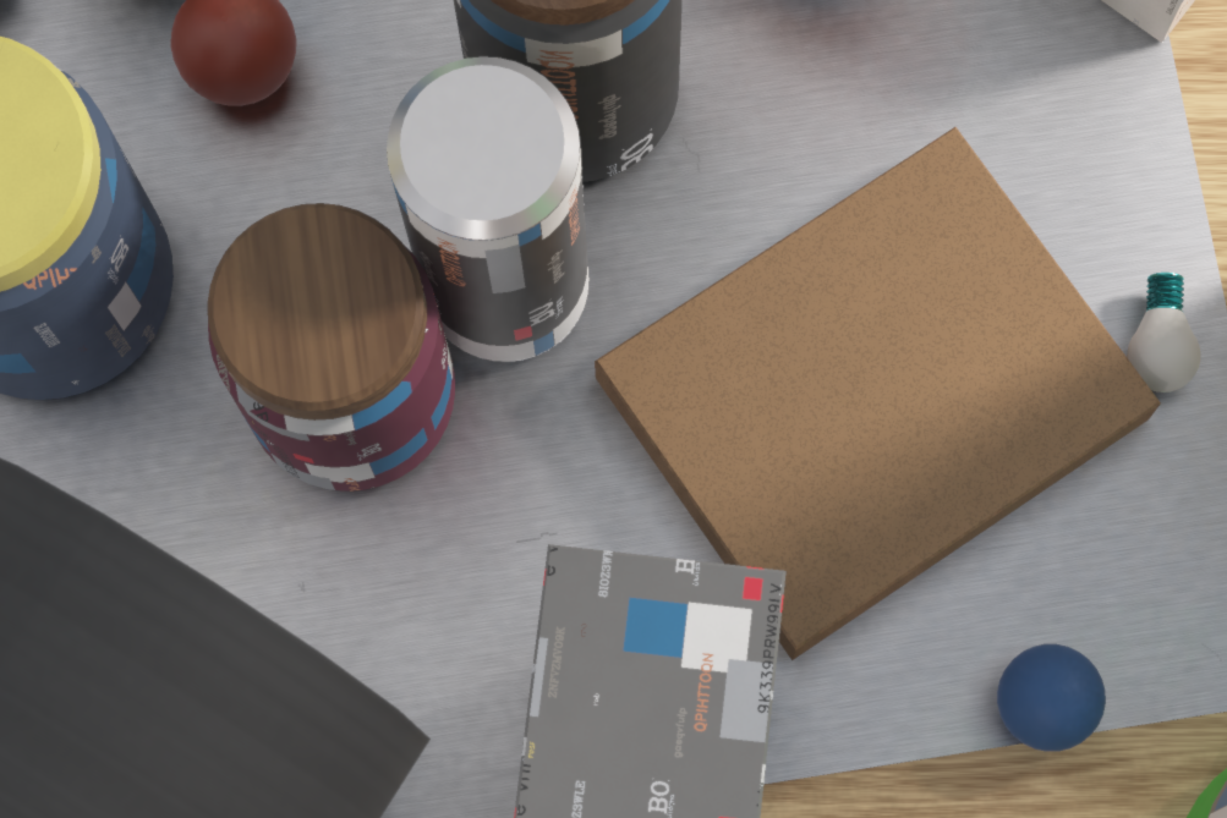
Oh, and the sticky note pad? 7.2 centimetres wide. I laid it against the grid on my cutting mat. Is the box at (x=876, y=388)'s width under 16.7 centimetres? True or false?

True

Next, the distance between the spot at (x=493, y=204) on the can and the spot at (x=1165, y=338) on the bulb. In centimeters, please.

23.3

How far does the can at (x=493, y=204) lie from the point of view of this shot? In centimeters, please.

72.8

